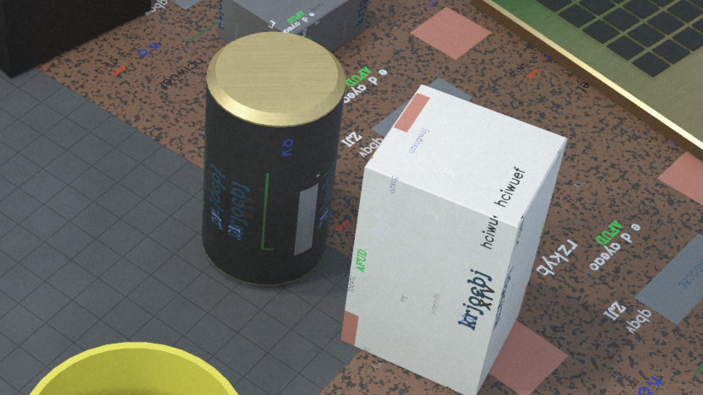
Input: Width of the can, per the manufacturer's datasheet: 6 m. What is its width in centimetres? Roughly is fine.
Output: Roughly 6 cm. The 6 m figure must have the wrong number or unit.
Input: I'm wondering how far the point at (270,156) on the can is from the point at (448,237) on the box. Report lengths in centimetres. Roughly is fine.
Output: 9 cm
